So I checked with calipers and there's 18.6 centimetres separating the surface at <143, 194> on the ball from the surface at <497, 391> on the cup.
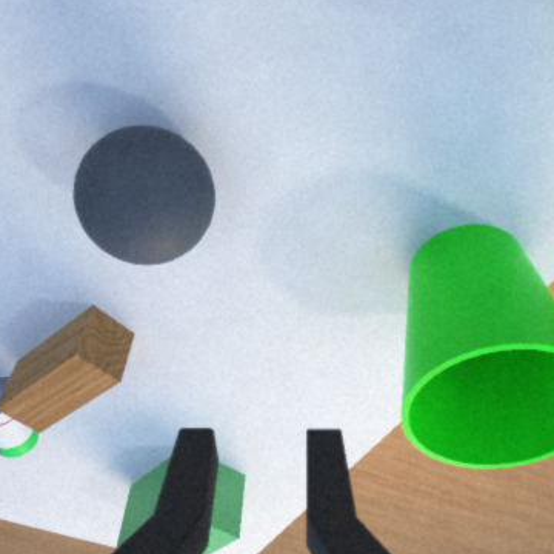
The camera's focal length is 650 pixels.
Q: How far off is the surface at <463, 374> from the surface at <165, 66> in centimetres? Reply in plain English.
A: Straight line: 19.5 centimetres.
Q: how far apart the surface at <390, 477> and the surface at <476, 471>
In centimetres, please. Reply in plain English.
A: Straight line: 27.1 centimetres.
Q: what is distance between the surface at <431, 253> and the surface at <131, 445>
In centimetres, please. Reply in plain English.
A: Straight line: 25.2 centimetres.
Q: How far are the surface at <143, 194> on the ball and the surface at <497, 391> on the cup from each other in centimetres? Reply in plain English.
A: I'll go with the given 18.6 centimetres.
